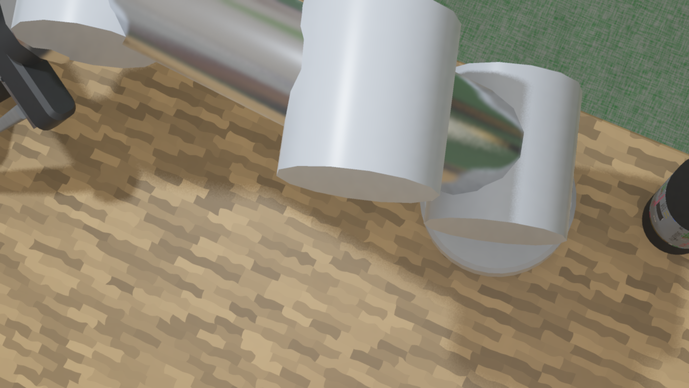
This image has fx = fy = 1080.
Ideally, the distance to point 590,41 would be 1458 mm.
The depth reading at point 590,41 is 1768 mm.
